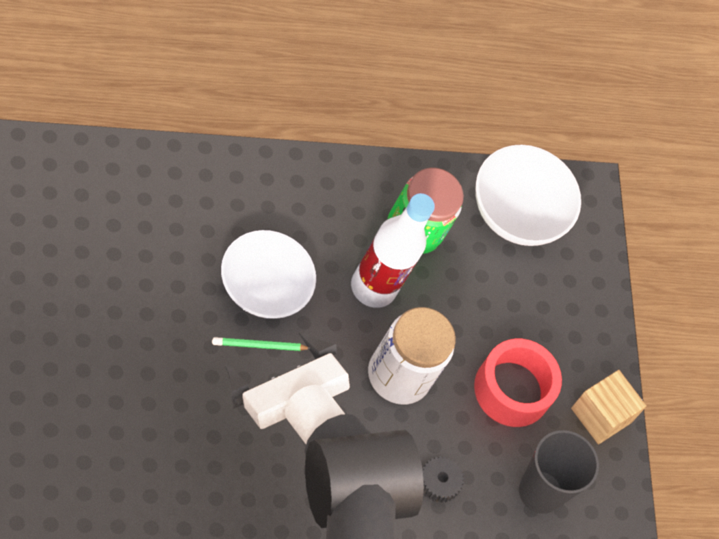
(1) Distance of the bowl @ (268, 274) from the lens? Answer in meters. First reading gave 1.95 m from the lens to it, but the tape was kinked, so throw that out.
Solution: 3.33 m.
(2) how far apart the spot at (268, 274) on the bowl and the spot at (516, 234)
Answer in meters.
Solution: 0.34 m.
